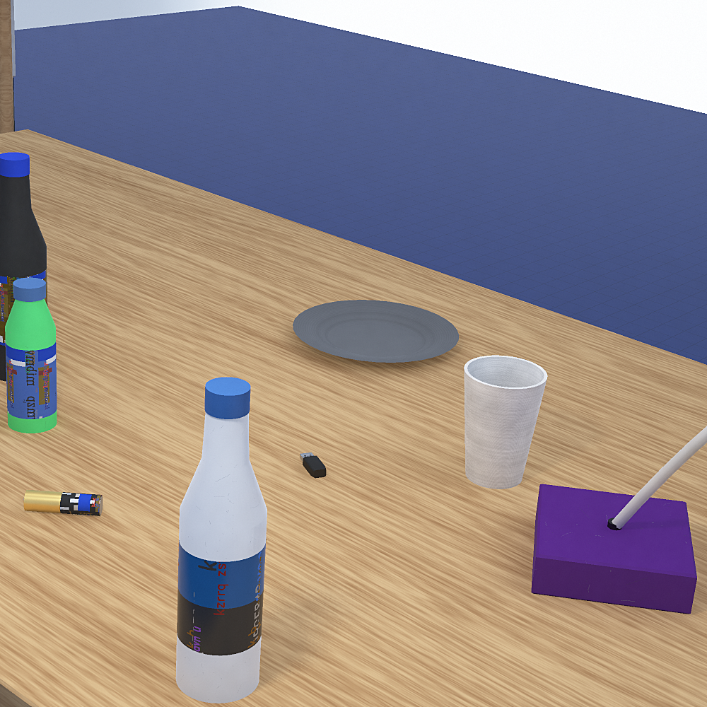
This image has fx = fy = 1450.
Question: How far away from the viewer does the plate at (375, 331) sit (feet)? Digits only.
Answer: 5.5

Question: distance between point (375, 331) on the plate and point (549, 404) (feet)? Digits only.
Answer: 0.8

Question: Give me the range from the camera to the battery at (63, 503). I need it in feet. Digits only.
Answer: 4.1

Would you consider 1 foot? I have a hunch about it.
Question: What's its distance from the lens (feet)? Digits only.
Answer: 4.1

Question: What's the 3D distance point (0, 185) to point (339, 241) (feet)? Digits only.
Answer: 2.1

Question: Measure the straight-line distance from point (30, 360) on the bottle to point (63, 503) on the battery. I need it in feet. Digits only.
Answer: 0.6

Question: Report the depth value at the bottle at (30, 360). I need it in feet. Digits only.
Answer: 4.5

